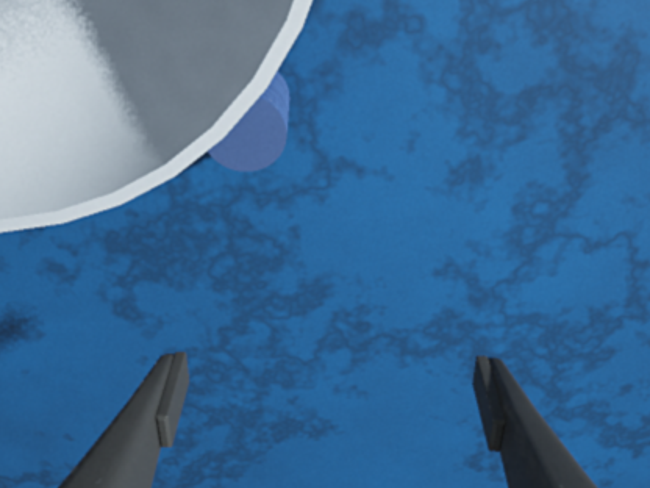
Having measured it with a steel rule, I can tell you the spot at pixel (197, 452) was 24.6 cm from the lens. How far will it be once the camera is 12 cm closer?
12.6 cm
